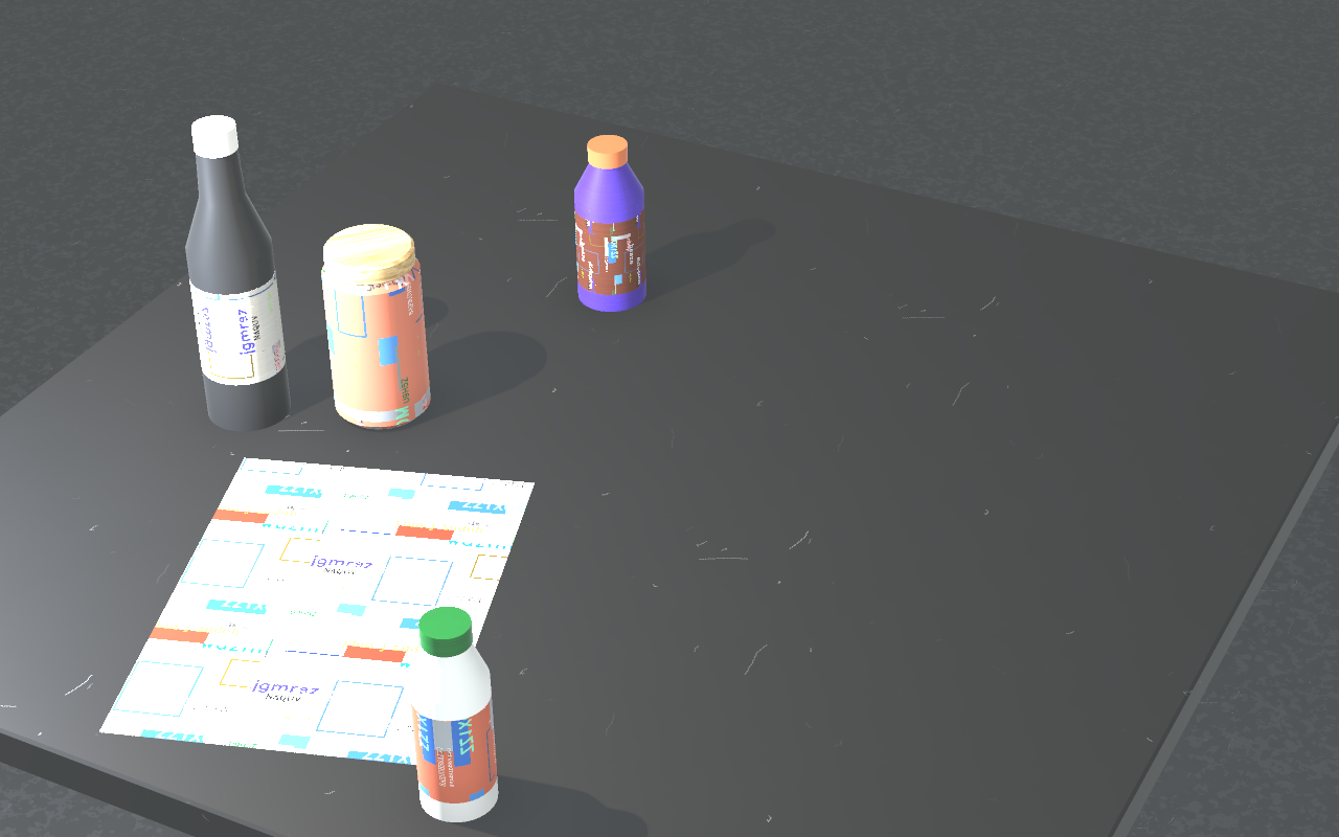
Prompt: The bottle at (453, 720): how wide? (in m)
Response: ~0.05 m.

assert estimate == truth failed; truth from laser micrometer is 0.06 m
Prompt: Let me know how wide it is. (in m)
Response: 0.06 m.

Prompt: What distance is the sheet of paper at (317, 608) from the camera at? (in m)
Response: ~2.22 m.

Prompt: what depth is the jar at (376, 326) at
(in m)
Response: ~2.37 m.

